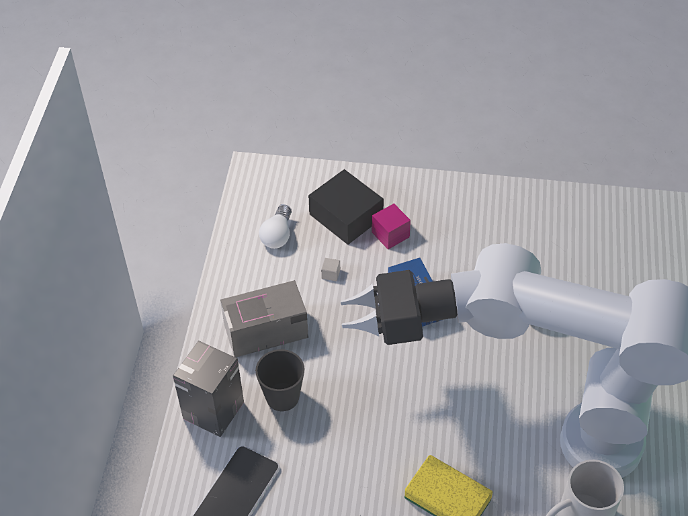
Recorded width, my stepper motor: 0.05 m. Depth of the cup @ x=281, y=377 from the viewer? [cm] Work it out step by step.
Actual span ≈ 6.9 cm
Edges: (258, 380), (302, 380)
Span in pixels = 302 − 258 = 44 px
Focal length ≈ 1150 px
Distance = focal length × actual span / span in pixels = 1150 × 6.9 / 44 = 180.3 cm
